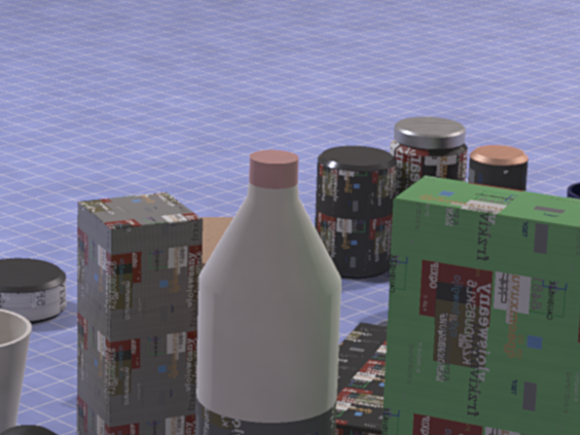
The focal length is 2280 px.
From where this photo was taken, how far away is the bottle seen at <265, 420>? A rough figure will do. ~5 ft.
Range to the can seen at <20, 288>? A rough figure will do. ~6 ft.
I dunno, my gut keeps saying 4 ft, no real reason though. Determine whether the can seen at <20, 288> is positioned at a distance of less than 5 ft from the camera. Nope.
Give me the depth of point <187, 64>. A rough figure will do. ~9 ft.
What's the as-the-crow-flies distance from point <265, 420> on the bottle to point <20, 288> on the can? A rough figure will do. ~2 ft.
